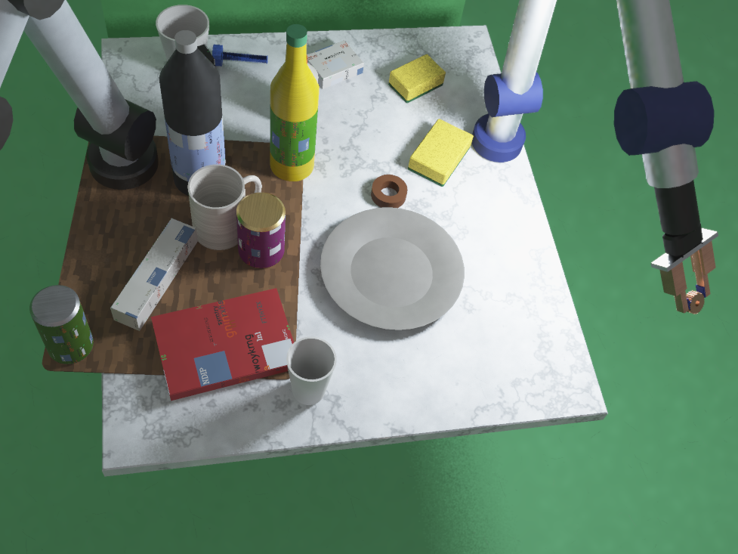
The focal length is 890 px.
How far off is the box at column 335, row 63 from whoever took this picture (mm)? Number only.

1641

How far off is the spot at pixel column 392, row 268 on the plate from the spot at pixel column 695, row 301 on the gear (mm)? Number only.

526

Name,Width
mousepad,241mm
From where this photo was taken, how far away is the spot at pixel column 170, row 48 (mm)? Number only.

1552

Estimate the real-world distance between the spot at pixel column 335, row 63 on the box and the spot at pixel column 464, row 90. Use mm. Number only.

246

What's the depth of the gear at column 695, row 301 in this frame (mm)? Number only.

1051

